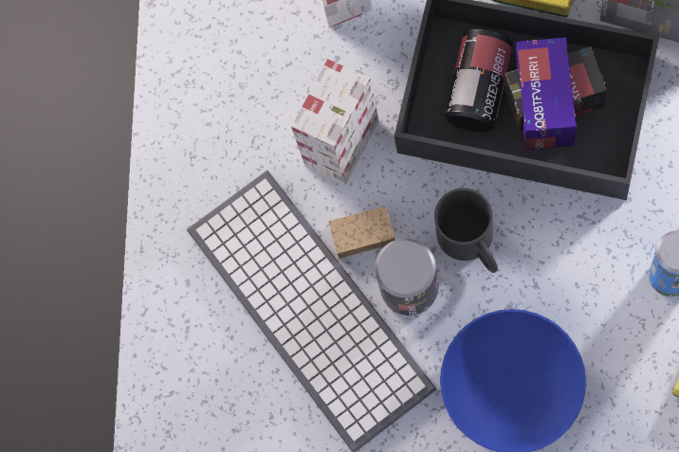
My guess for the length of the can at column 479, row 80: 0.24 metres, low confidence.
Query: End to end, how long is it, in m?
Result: 0.13
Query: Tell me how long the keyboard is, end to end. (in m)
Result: 0.36
